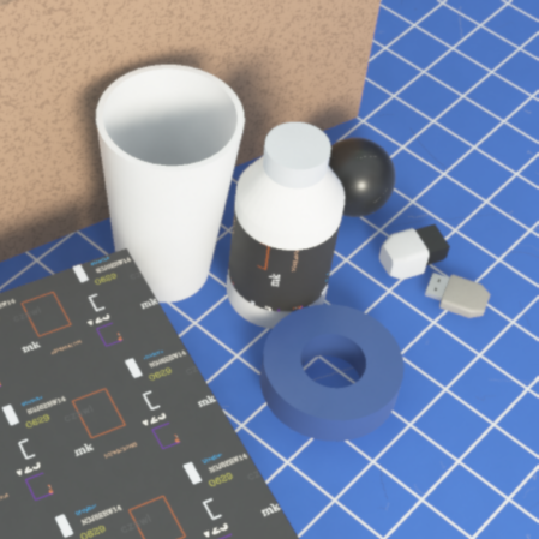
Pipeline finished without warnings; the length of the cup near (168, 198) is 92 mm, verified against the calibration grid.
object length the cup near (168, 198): 92 mm.
